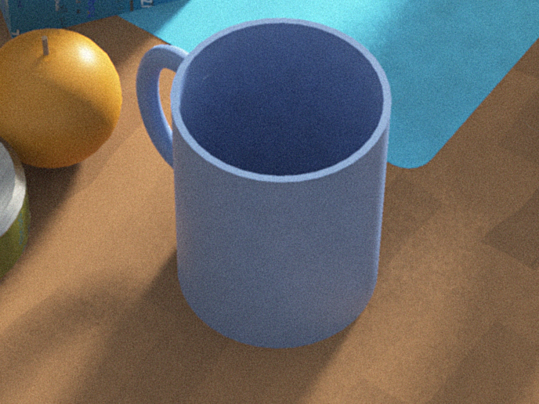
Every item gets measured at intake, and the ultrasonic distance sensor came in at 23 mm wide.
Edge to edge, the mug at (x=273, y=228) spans 93 mm.
